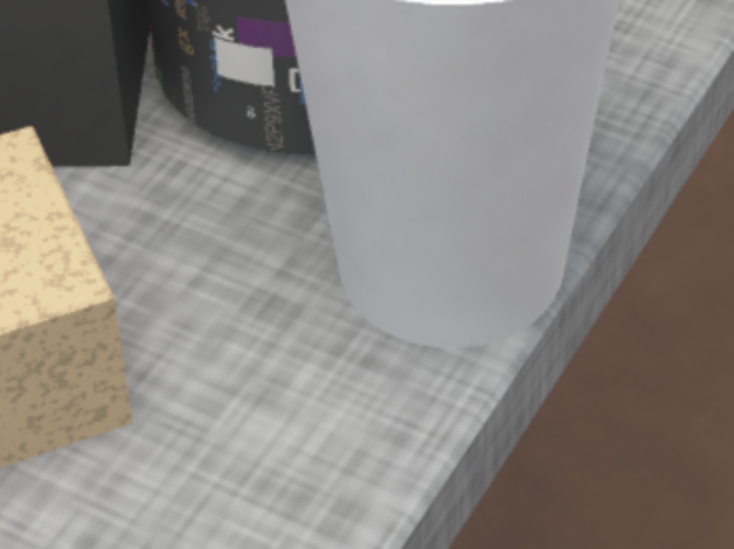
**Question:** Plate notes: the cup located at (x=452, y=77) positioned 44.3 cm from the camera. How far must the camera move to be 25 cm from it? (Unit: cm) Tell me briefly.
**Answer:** That comes to 19.3 cm.

